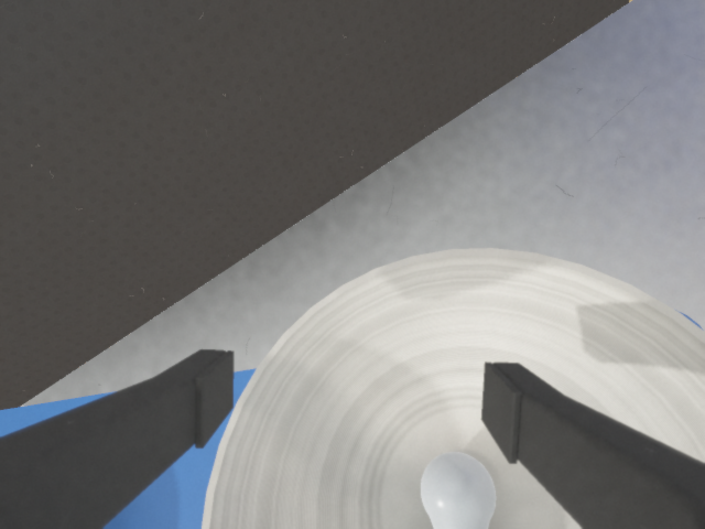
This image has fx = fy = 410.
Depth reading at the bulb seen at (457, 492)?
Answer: 13.6 centimeters
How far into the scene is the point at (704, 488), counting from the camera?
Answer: 6.3 centimeters
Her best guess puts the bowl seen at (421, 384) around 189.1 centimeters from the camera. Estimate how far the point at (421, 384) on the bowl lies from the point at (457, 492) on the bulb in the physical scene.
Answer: 4.9 centimeters
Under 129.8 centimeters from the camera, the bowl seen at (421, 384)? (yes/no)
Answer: Yes
